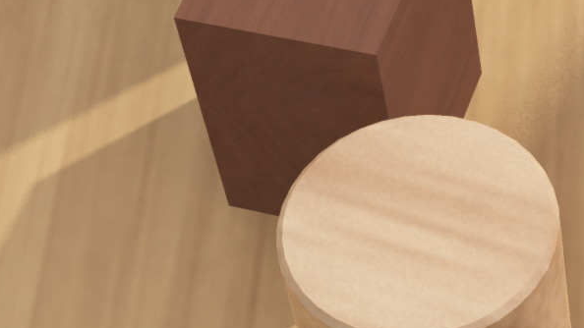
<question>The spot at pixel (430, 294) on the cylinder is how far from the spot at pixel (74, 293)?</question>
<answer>Just about 84 millimeters.</answer>
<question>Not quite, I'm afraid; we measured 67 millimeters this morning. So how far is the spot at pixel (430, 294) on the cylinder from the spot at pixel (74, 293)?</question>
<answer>67 millimeters, as you mentioned.</answer>
